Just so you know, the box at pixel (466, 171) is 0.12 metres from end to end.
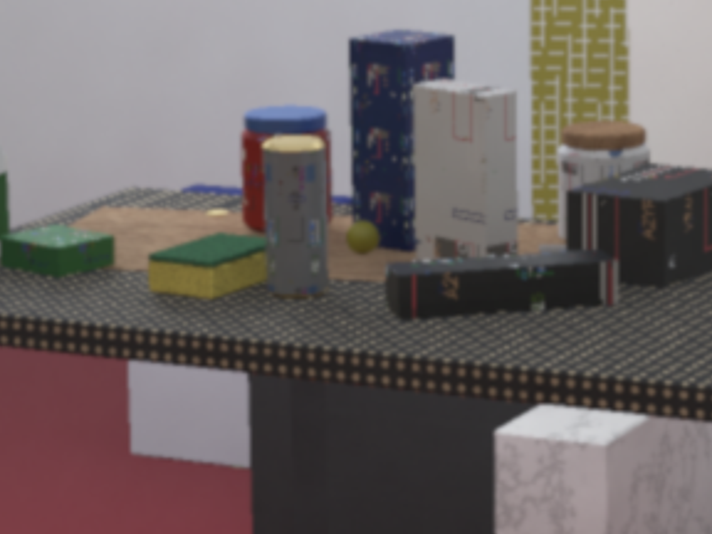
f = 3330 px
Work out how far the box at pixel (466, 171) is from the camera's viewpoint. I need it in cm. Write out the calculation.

Physical span = 12.0 cm (from the question)
Edge pixels: (464, 82), (467, 255)
Span in pixels = sqrt((467 - 464)**2 + (255 - 82)**2) = 173 px
Depth = focal length * physical span / span in pixels = 3330 * 12.0 / 173 = 231.0 cm
